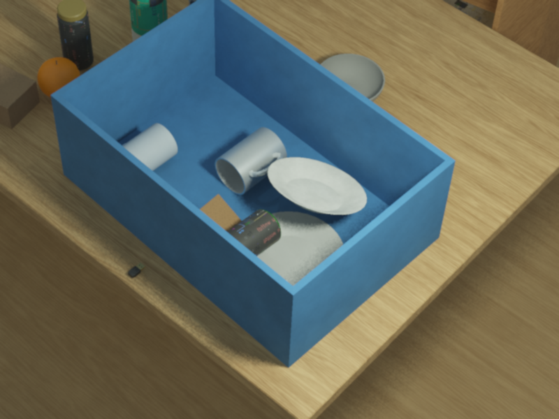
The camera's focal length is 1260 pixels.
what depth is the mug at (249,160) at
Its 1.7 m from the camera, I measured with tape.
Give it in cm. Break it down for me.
Distance from the camera = 170.0 cm (your figure)
Answer: 170.0 cm
